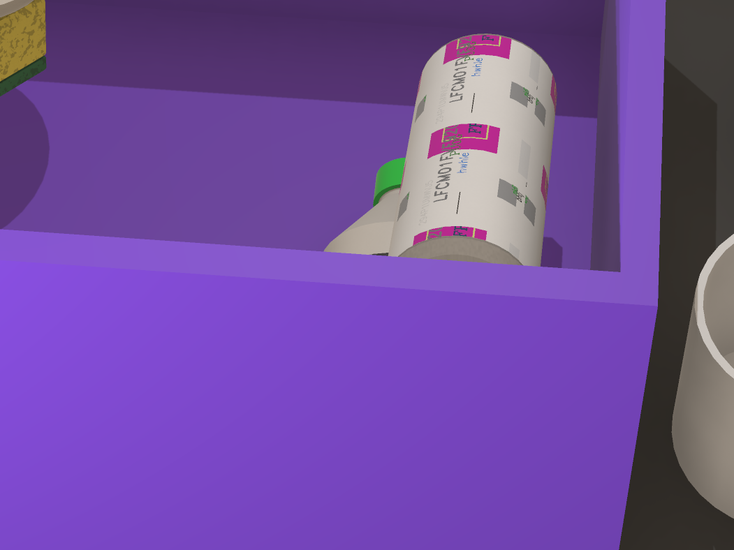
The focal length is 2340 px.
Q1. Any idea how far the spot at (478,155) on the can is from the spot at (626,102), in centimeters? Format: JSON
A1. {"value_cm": 11.9}

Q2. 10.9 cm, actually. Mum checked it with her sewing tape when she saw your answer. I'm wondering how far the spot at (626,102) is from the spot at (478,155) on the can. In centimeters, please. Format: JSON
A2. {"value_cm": 10.9}

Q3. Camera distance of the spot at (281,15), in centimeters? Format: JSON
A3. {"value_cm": 93}

